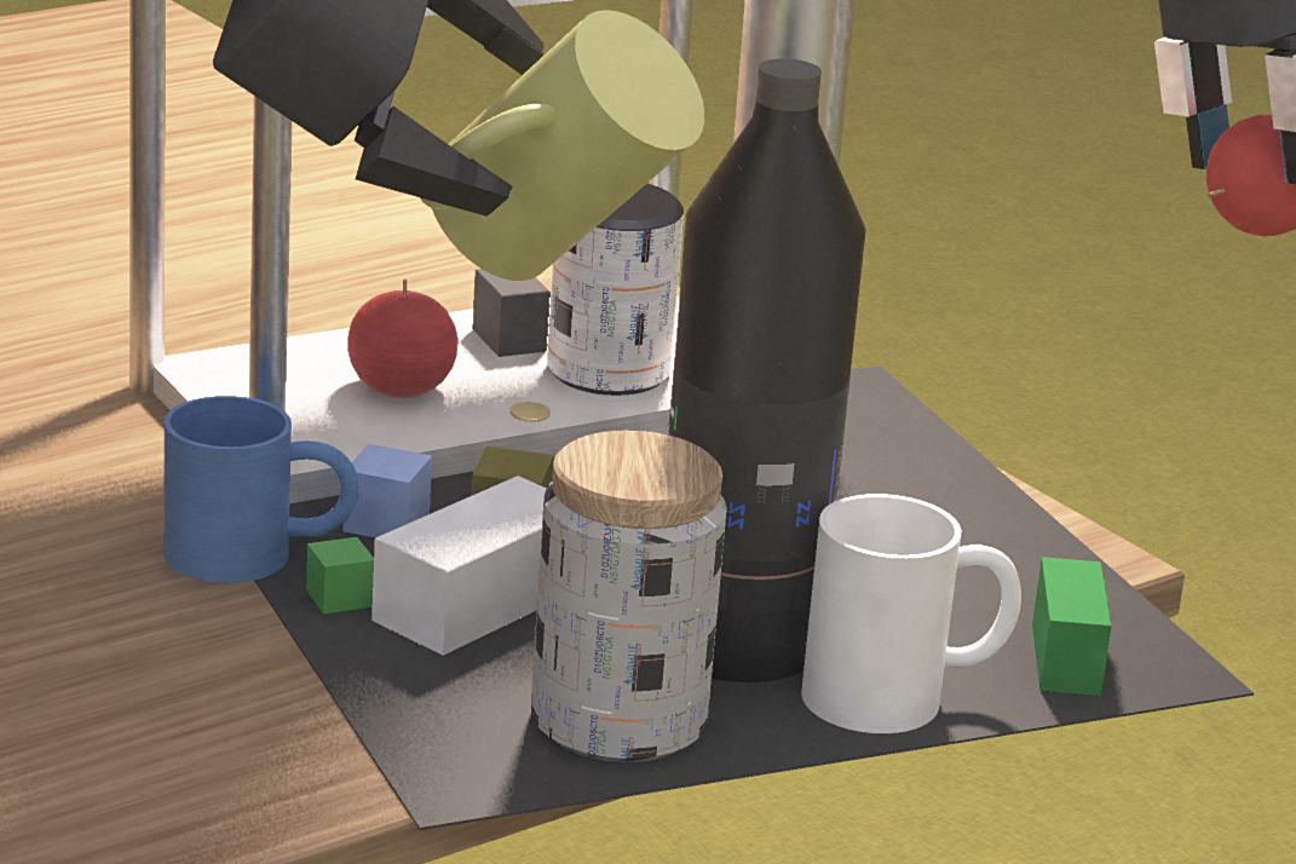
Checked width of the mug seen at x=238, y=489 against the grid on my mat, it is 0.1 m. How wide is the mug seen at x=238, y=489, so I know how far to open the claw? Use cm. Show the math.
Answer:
Real size = 10.0 cm, as given
There's nothing to calculate: the width is 10.0 cm.
